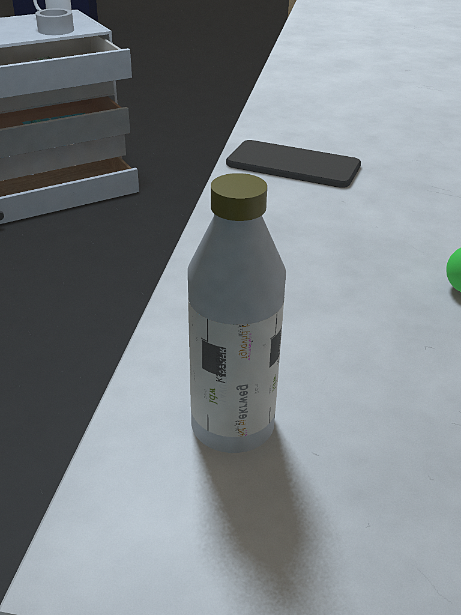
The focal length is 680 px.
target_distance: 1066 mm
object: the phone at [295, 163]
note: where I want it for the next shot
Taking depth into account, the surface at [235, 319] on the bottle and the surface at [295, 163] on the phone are 448 mm apart.
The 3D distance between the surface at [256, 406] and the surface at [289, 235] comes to 283 mm.
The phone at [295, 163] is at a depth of 780 mm.
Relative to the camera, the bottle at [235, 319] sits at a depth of 373 mm.
